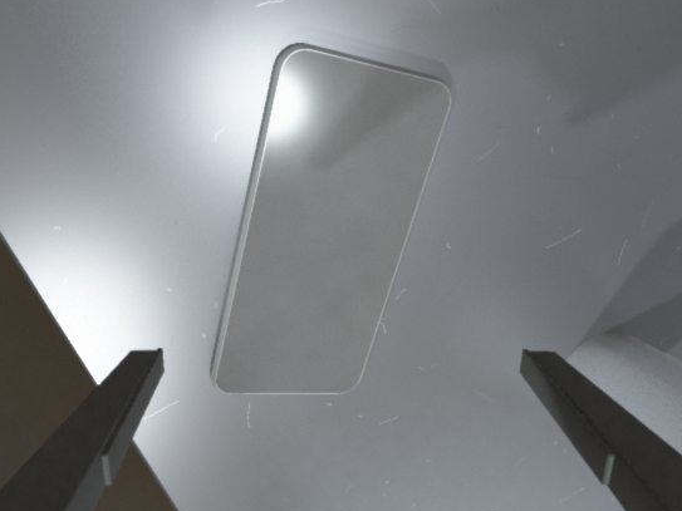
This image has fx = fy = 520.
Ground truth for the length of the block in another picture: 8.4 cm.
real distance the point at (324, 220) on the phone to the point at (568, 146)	12.2 cm.
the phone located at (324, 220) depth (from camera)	20.7 cm.
